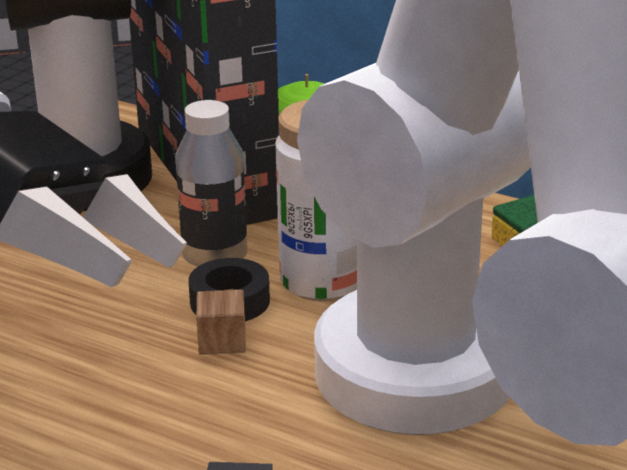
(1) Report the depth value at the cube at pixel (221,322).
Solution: About 84.9 centimetres
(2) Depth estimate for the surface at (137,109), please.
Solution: About 114.5 centimetres
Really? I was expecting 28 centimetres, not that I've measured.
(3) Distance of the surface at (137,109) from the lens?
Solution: About 114.5 centimetres
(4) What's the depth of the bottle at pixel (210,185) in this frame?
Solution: About 92.2 centimetres
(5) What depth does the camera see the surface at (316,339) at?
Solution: About 81.8 centimetres
